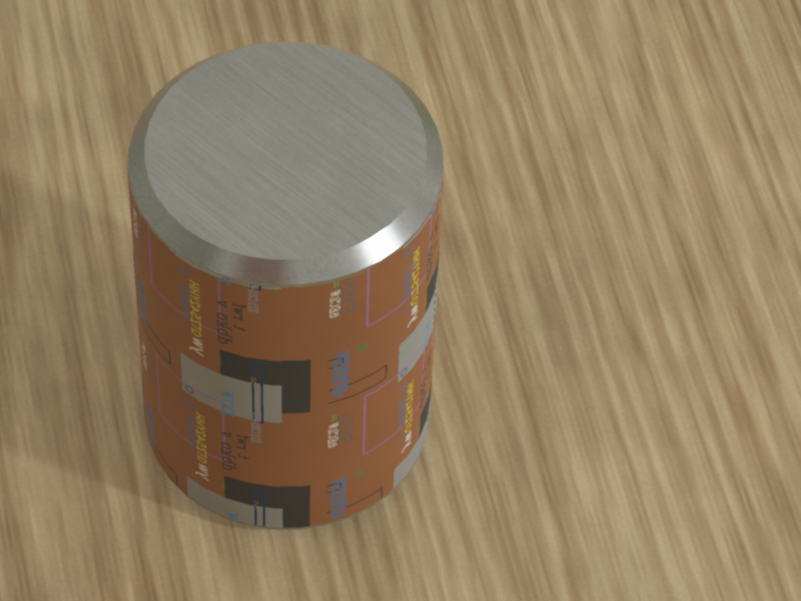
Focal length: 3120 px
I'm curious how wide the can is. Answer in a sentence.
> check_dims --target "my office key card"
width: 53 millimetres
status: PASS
The span of the can from edge to edge is 72 millimetres.
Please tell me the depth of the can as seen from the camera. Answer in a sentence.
The depth of the can is 709 millimetres.
